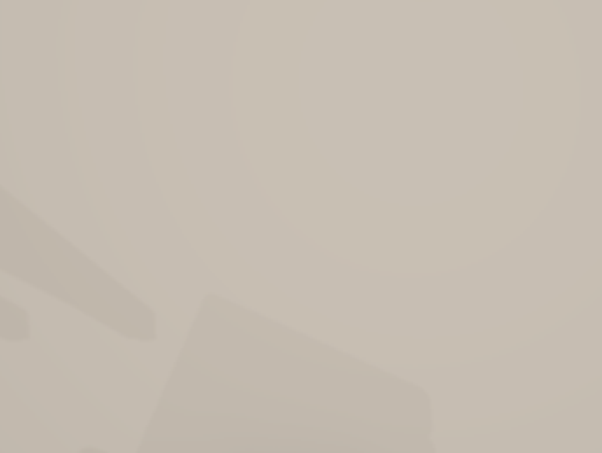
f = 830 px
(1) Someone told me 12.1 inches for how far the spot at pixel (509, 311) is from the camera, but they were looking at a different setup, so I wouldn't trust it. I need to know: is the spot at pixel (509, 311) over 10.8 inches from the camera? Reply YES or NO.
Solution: NO
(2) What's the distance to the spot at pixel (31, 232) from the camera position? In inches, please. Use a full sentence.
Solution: The depth at the spot at pixel (31, 232) is 8.4 inches.
